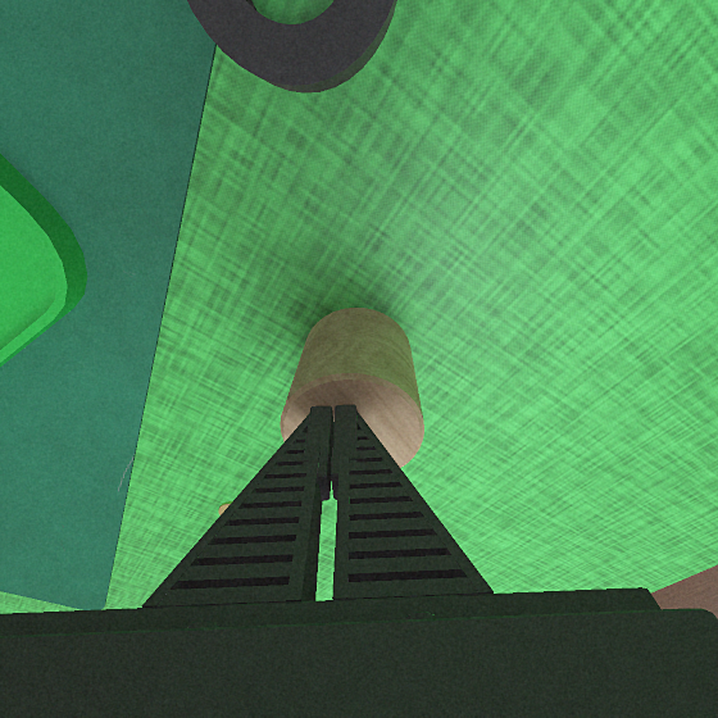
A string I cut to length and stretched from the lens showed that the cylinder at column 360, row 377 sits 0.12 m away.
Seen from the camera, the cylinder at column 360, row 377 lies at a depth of 0.12 m.
